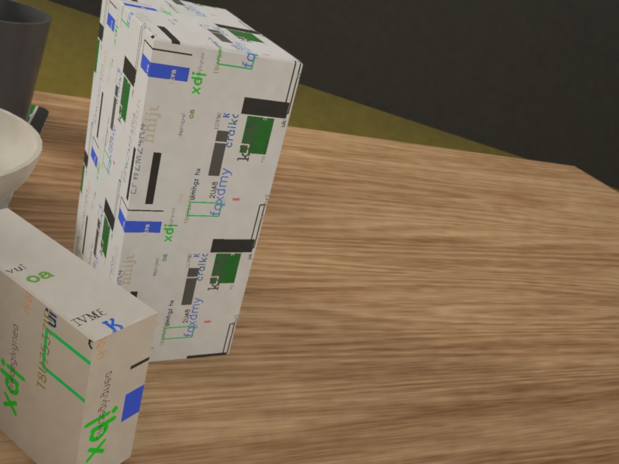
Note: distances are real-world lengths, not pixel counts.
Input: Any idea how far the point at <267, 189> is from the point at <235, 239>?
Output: 2.8 centimetres
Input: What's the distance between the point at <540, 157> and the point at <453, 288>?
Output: 322.7 centimetres
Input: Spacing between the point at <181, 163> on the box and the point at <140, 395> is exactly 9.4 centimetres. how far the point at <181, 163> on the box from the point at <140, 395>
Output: 9.4 centimetres
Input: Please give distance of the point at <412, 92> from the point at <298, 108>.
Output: 72.1 centimetres
